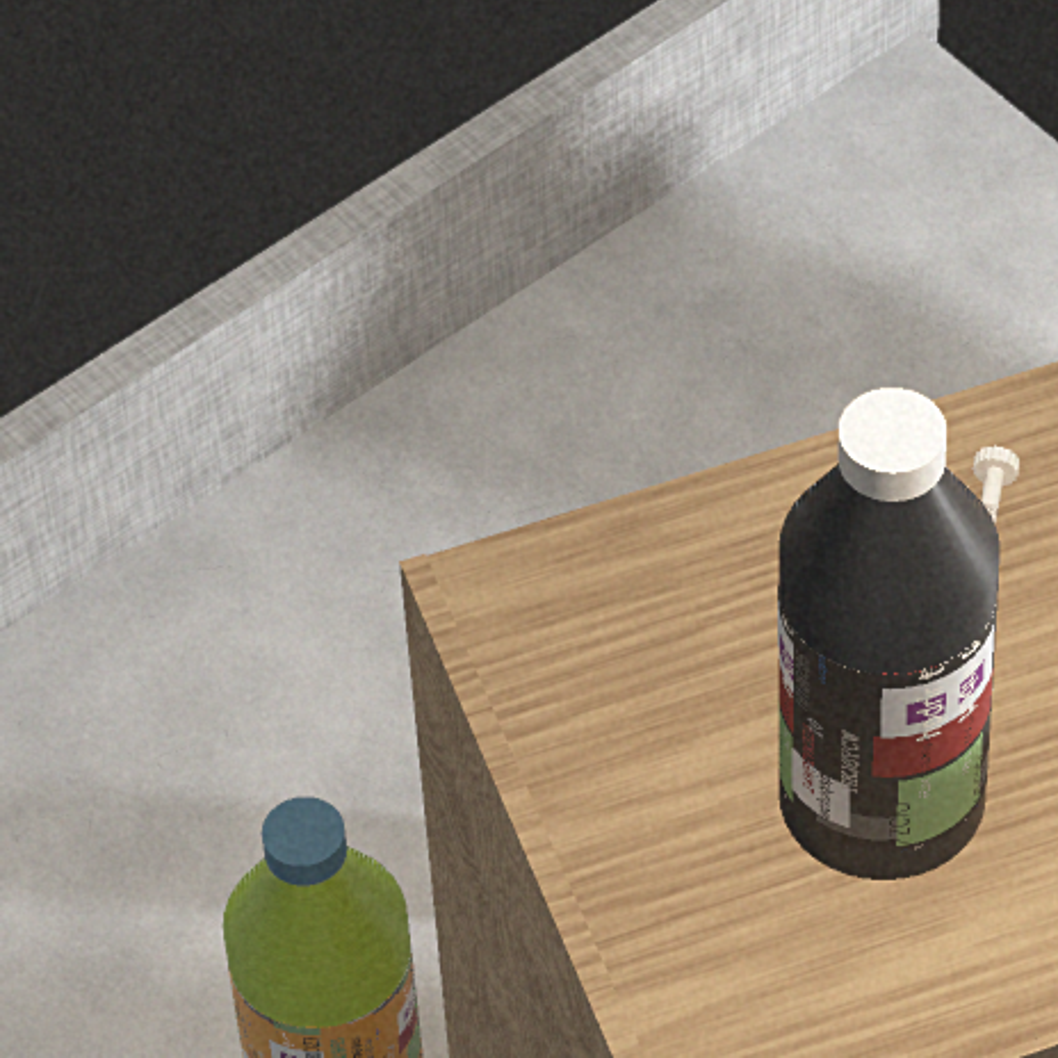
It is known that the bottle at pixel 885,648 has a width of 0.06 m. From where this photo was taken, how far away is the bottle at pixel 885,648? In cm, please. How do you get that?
True size ≈ 6.0 cm (from the question)
Endpoints: (778, 633), (995, 633)
Apparent size = 995 - 778 = 217 px
Focal length ≈ 5050 px
Distance = focal length · true size / apparent size = 5050 · 6.0 / 217 = 139.6 cm
